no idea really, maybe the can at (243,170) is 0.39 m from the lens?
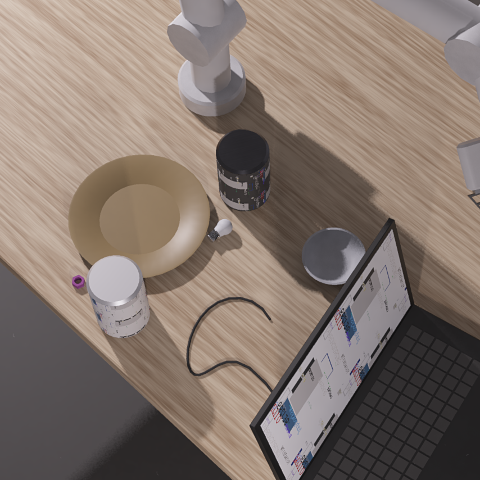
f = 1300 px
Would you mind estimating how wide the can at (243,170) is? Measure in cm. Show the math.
Distance ~ 178.6 cm
Opposite edges: (217, 170), (269, 169)
Span in pixels = sqrt((269 - 217)**2 + (170 - 169)**2) = 52 px
Real span = distance * span in pixels / focal length = 178.6 * 52 / 1300 = 7.1 cm
